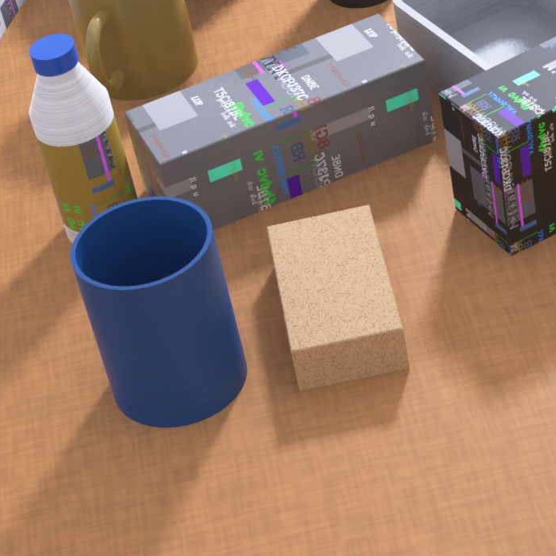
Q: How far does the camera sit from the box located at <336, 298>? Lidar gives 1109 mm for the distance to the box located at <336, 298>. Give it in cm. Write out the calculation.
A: Distance from the camera ~ 110.9 cm (given)
There's nothing to calculate: the depth is 110.9 cm.
